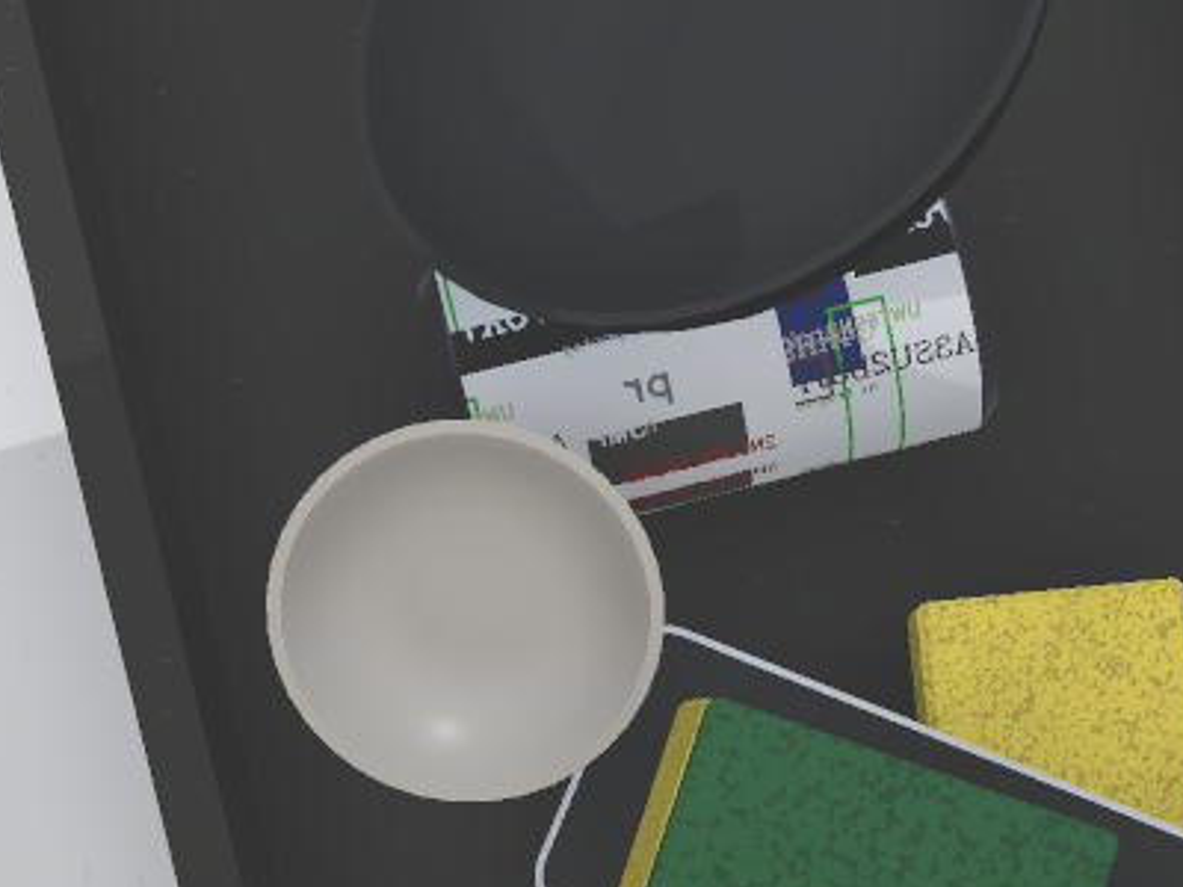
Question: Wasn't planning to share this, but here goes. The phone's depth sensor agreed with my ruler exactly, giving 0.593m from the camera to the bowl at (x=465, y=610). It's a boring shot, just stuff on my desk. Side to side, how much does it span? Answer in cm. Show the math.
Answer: Distance ≈ 59.3 cm (your figure)
Edge pixels: (267, 610), (663, 610)
Size in the image = 663 - 267 = 396 px
Focal length ≈ 3040 px
True size = distance * size in the image / focal length = 59.3 * 396 / 3040 = 7.7 cm
